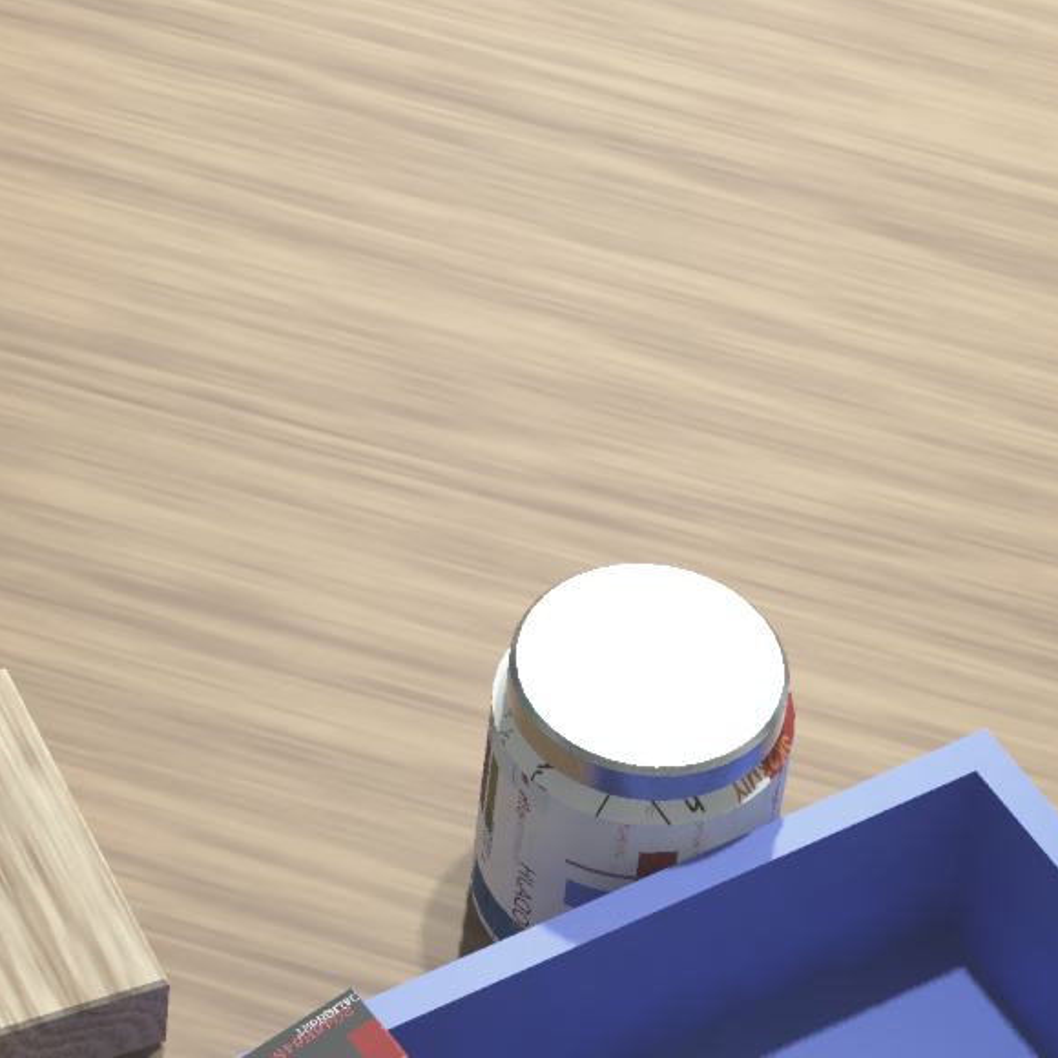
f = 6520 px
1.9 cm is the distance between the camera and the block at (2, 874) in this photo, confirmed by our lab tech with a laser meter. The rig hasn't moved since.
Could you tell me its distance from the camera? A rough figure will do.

It looks closer to 1.9 m, so I'd double-check that 1.9 cm.

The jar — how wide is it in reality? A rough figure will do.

Something like 0.1 m.

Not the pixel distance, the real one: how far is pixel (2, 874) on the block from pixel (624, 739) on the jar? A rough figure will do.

Straight line: 0.2 m.

